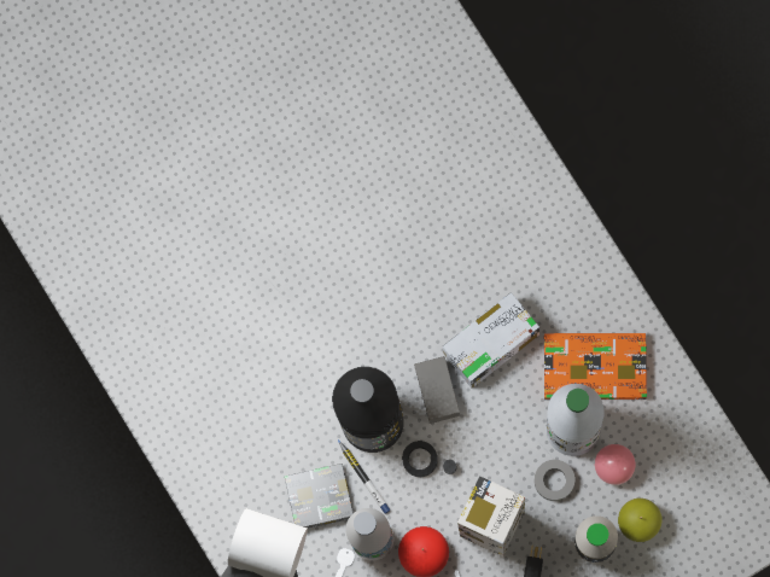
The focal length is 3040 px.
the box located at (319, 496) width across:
8 cm.
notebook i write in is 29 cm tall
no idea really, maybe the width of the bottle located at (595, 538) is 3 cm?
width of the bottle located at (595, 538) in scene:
6 cm.
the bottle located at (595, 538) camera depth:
412 cm.
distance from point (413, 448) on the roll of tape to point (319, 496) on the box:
15 cm.
